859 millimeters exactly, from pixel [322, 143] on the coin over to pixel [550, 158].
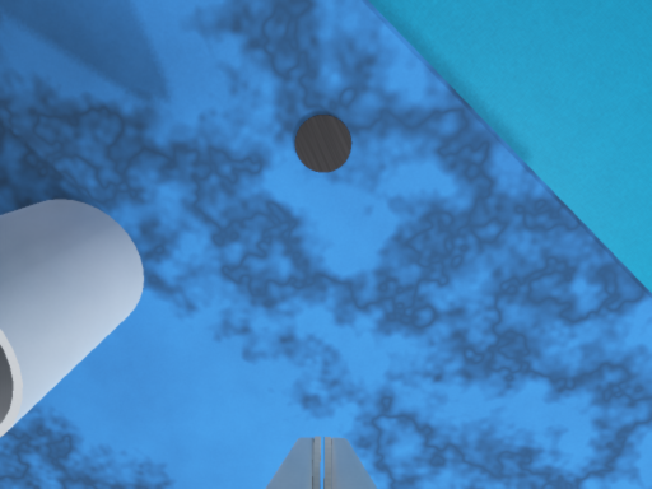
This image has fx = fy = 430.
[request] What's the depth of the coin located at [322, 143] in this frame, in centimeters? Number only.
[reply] 18.1
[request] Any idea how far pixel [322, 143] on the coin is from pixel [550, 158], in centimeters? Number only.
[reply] 85.9
